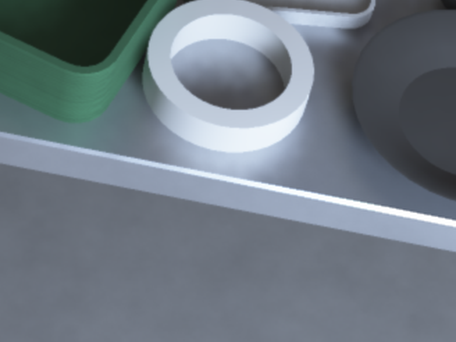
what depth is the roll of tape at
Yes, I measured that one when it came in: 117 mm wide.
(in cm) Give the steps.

Real size ≈ 11.7 cm (from the question)
Edge pixels: (147, 48), (307, 101)
Size in the image = √((307 - 147)² + (101 - 48)²) = 169 px
Focal length ≈ 1950 px
Distance = focal length × real size / size in the image = 1950 × 11.7 / 169 = 135.0 cm
